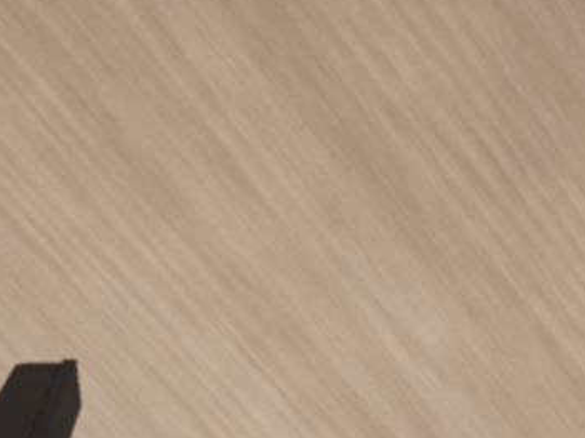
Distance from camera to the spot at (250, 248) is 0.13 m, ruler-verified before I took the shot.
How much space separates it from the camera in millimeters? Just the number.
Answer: 130
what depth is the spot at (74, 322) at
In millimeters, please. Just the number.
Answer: 135
